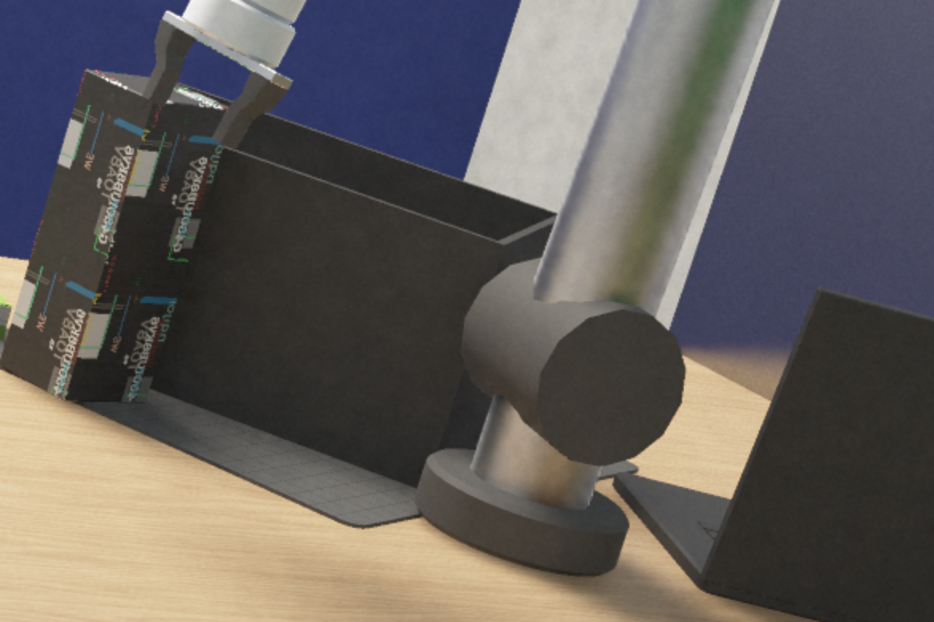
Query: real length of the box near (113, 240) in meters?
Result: 0.2 m
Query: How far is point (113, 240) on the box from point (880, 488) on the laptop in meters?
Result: 0.51 m
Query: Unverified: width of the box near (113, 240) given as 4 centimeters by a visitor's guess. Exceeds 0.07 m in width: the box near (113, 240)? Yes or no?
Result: Yes
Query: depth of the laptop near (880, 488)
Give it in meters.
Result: 2.14 m
